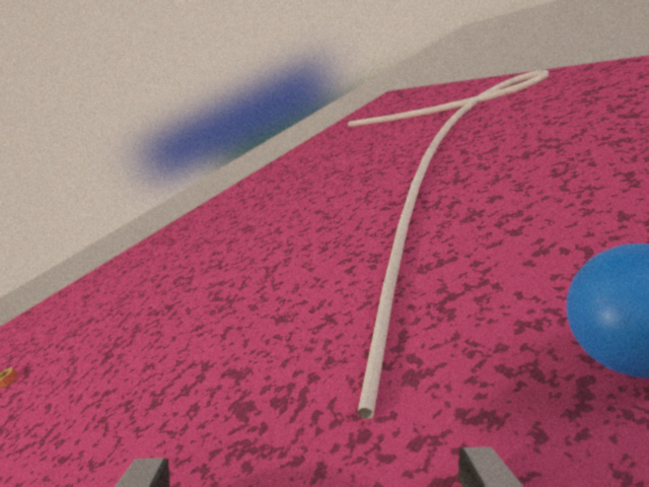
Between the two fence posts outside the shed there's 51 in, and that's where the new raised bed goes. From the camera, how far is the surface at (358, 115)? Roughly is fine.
Approximately 24 in.
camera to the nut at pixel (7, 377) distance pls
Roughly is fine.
Approximately 14 in.
